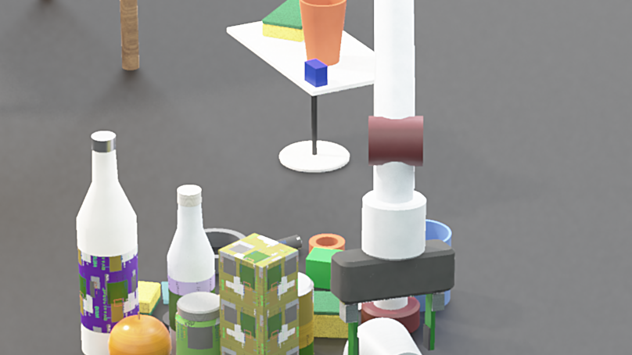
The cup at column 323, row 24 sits 13.4 ft from the camera.
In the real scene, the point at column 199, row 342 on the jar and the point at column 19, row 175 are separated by 2.5 ft, point to point.
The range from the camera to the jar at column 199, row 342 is 11.6 ft.
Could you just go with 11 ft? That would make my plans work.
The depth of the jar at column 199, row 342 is 11.6 ft.
